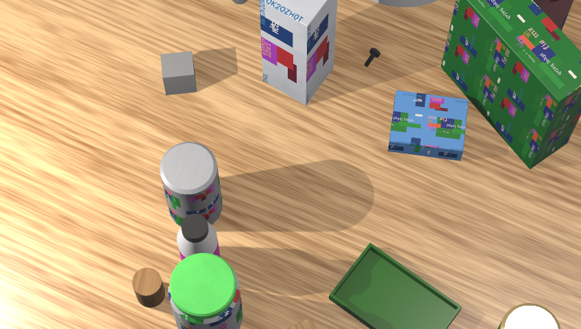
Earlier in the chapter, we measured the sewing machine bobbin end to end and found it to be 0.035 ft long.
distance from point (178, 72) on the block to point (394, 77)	0.9 ft.
